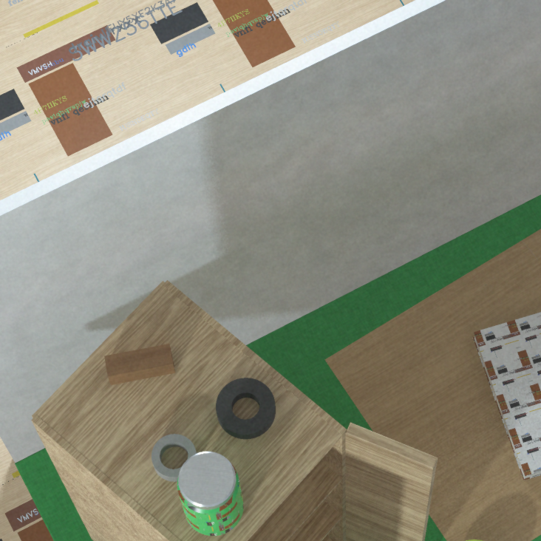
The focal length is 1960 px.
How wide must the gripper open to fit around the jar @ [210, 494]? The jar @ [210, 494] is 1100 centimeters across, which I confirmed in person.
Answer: Roughly 7 centimeters. The 1100 centimeters figure must have the wrong number or unit.
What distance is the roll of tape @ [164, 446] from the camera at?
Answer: 222 centimeters
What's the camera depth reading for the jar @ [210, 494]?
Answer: 209 centimeters
